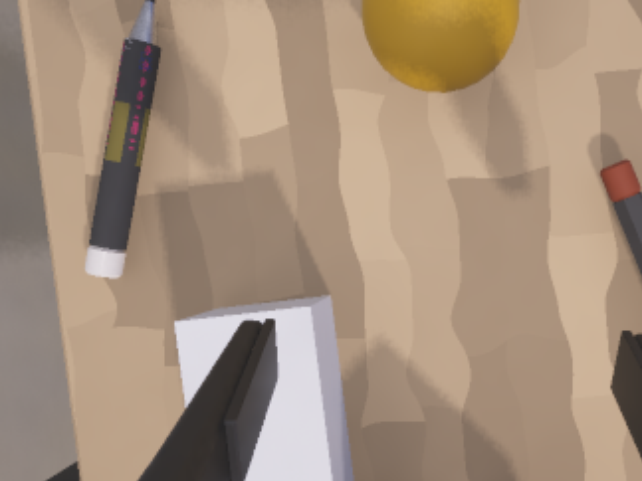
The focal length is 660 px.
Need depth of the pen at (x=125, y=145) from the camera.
The distance between the lens and the pen at (x=125, y=145) is 208 millimetres.
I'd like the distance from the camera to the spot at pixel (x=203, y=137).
The distance from the camera to the spot at pixel (x=203, y=137) is 215 millimetres.
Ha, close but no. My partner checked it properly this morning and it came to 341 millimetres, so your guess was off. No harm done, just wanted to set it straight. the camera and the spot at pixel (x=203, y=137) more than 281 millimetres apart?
yes
